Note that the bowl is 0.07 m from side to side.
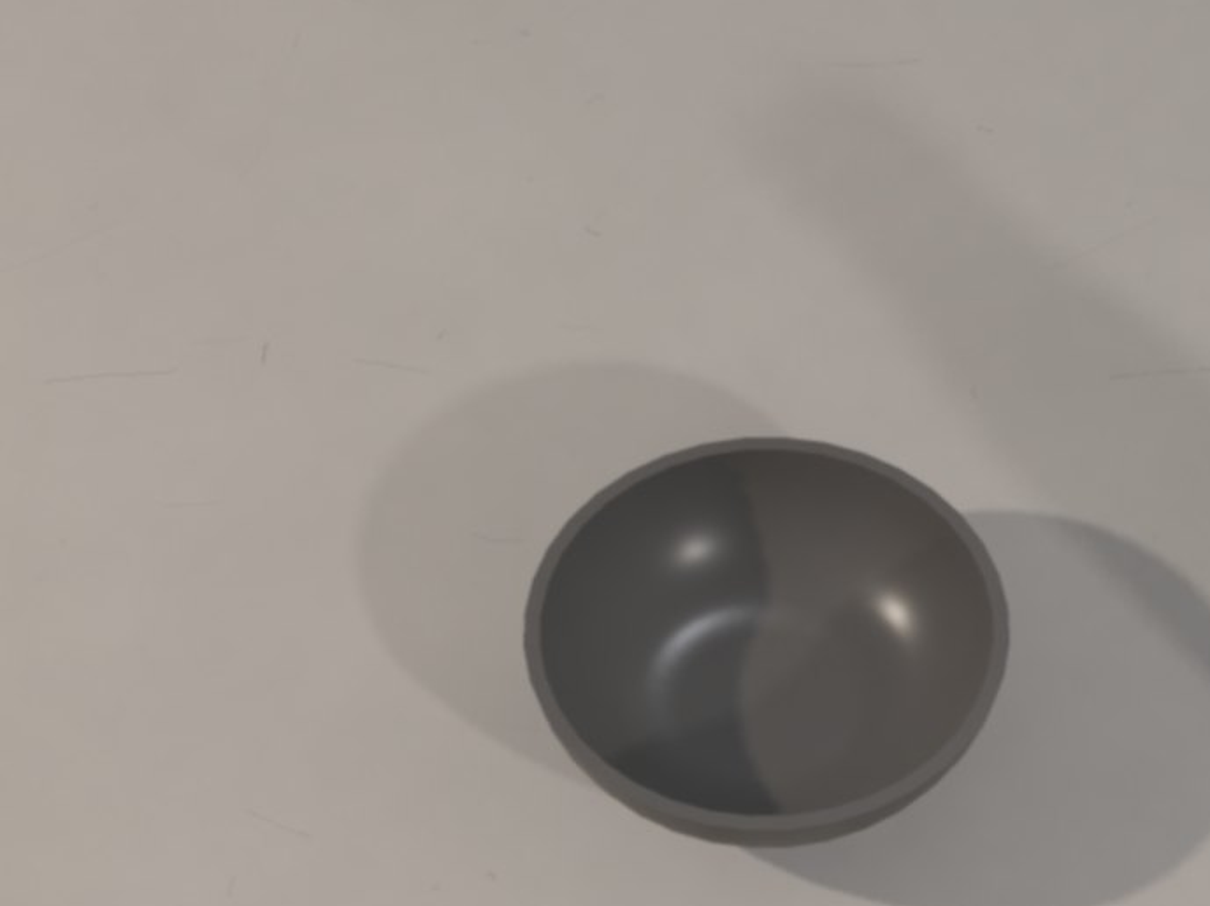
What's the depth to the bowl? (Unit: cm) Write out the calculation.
Real size = 7.0 cm, as given
Endpoints: (524, 642), (1008, 642)
Size in the image = 1008 − 524 = 484 px
Focal length ≈ 4600 px
Depth = focal length × real size ÷ size in the image = 4600 × 7.0 ÷ 484 = 66.5 cm
